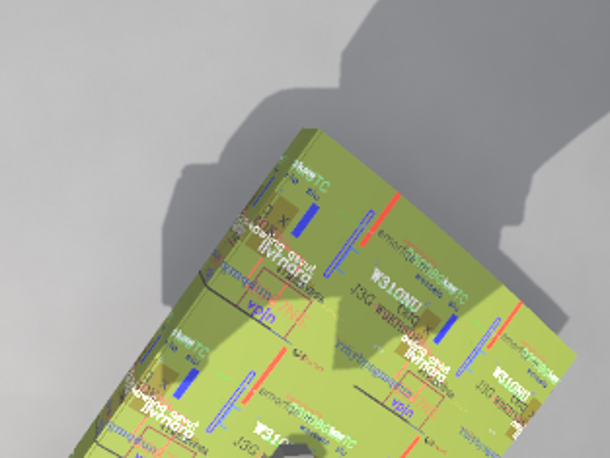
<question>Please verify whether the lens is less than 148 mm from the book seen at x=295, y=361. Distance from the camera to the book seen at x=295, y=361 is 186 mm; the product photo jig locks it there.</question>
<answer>No.</answer>
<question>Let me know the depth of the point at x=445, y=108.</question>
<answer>The depth is 206 mm.</answer>
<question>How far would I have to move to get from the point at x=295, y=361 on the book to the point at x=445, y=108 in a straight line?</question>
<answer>I get 95 mm.</answer>
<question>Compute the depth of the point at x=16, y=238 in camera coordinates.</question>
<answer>It's 177 mm away.</answer>
